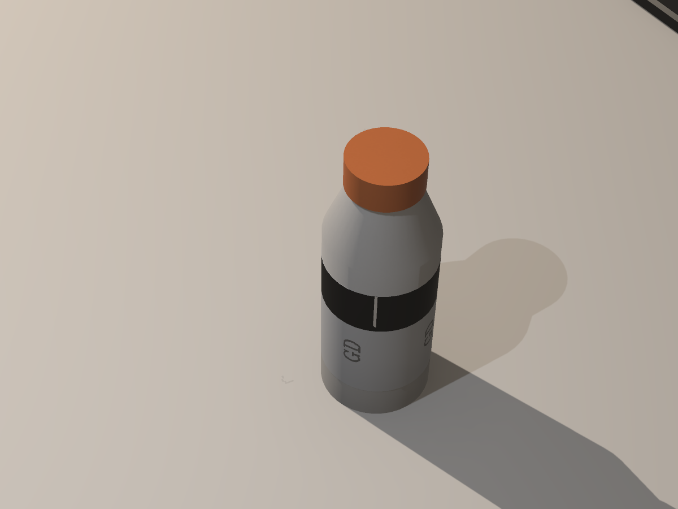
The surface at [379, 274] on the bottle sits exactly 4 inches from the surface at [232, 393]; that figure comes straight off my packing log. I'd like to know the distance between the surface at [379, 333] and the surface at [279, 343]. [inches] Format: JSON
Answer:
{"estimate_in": 3}
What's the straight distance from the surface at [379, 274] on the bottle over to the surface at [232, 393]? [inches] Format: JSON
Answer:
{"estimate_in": 4}
